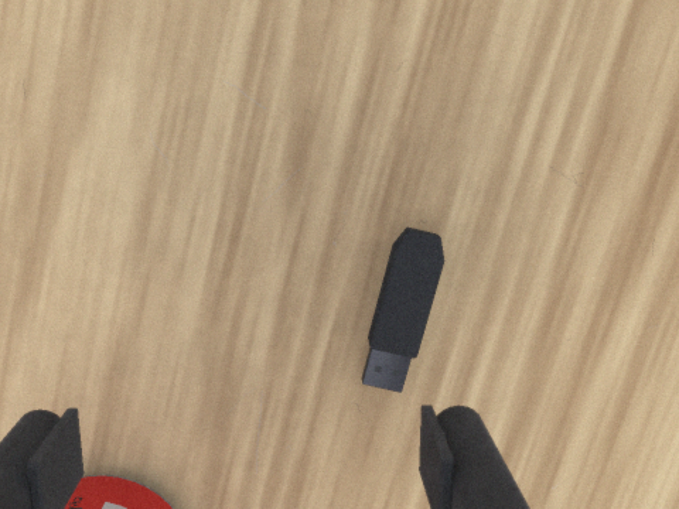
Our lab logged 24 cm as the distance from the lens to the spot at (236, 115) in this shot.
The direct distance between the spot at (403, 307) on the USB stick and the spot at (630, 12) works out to 13 cm.
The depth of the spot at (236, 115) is 24 cm.
